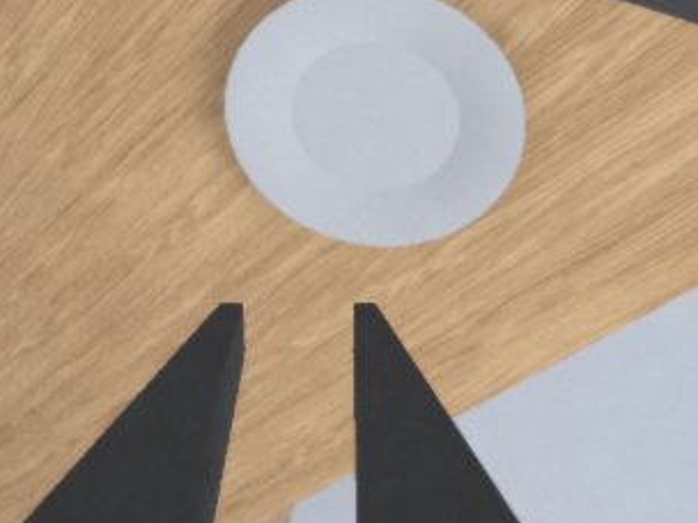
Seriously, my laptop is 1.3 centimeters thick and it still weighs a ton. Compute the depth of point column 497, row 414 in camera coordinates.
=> 185.9 centimeters
